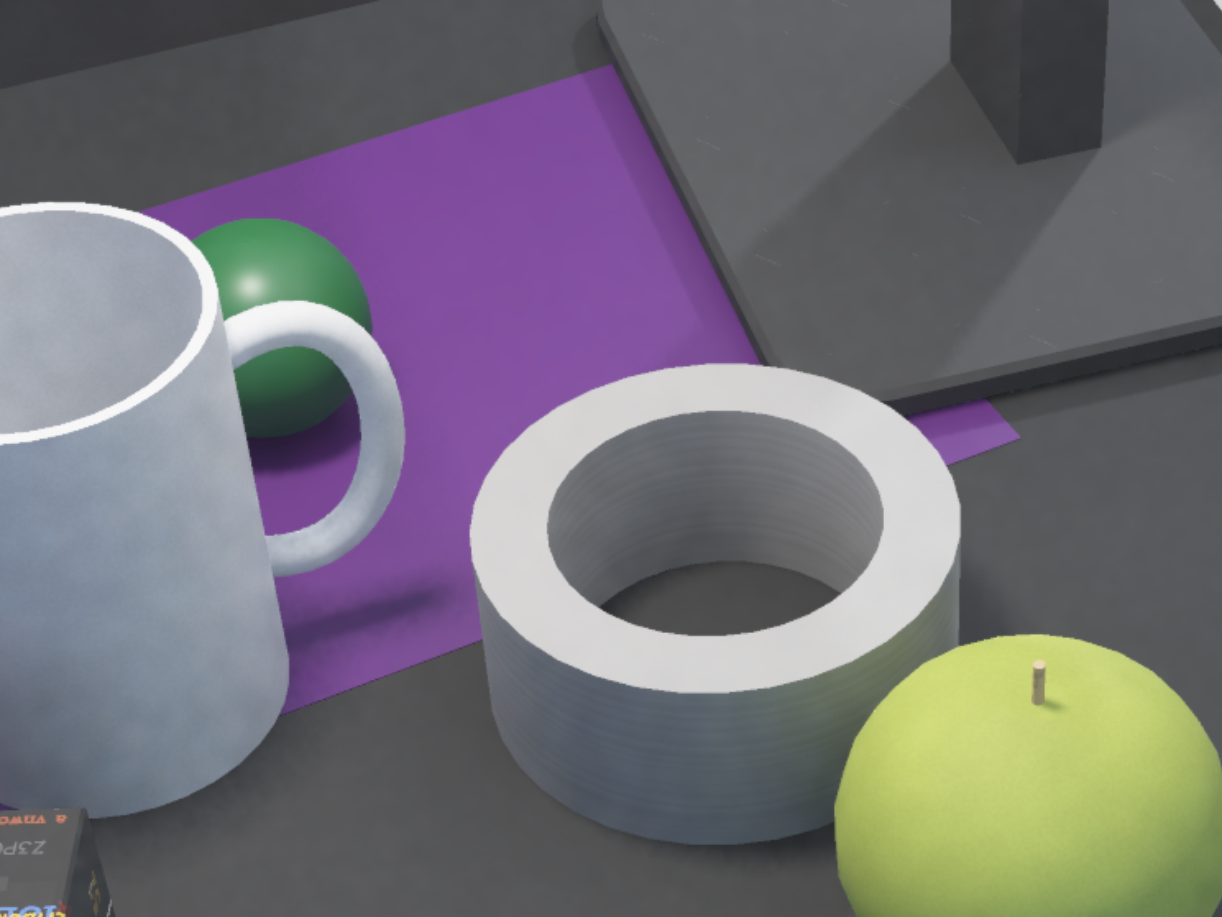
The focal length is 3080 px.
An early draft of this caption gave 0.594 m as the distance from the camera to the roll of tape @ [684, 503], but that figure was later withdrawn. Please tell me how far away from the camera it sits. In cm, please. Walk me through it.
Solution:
True size ≈ 10.6 cm
Endpoints: (478, 604), (958, 604)
Size in the image = 958 - 478 = 480 px
Depth = focal length * true size / size in the image = 3080 * 10.6 / 480 = 68.0 cm
